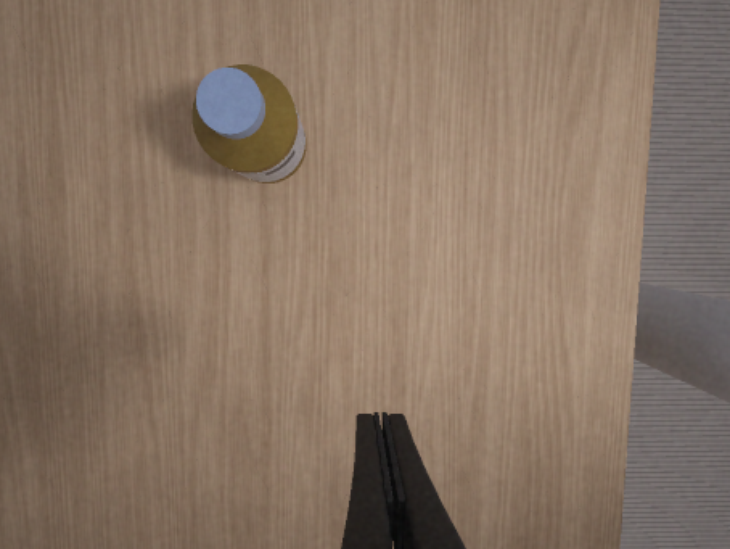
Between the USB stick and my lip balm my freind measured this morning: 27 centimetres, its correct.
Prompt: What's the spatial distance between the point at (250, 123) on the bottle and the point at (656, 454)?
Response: about 155.3 centimetres

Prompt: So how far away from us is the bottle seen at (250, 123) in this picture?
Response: about 21.4 centimetres

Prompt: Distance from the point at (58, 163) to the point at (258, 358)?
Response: about 19.8 centimetres

